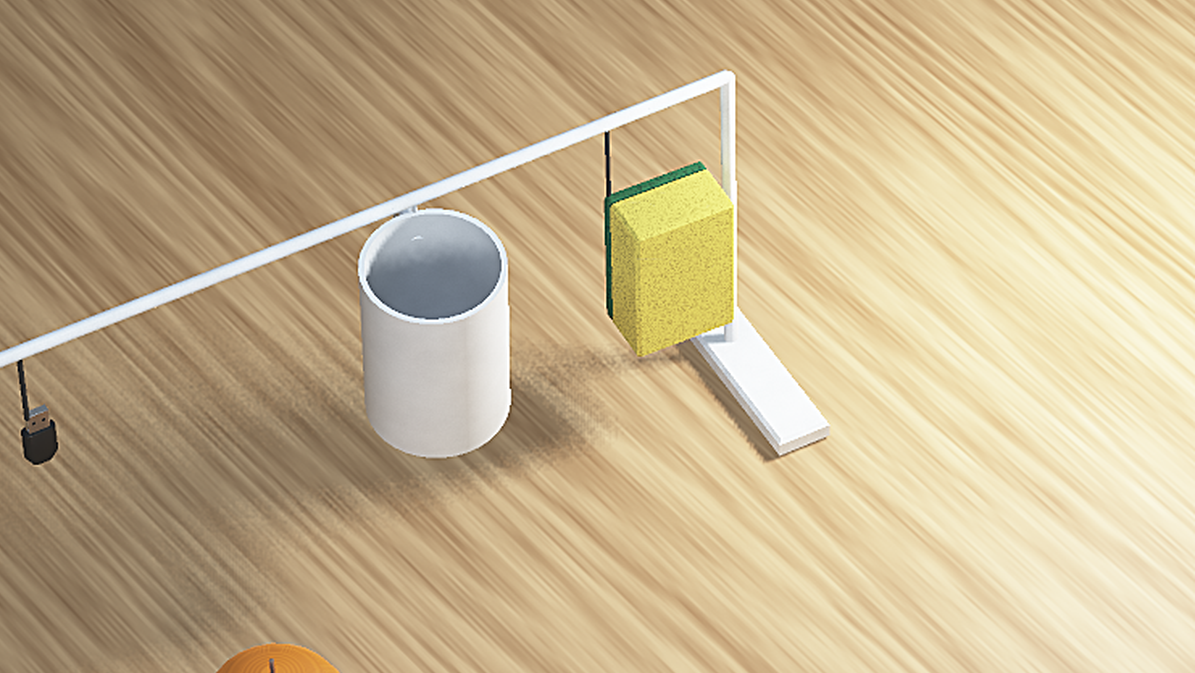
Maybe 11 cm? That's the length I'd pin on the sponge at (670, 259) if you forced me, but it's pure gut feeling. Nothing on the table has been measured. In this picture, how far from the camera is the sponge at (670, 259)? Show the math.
Real span ≈ 9.4 cm
Edges: (669, 173), (669, 344)
Span in pixels = 344 - 173 = 171 px
Focal length ≈ 6170 px
Depth = focal length × real span / span in pixels = 6170 × 9.4 / 171 = 339.2 cm
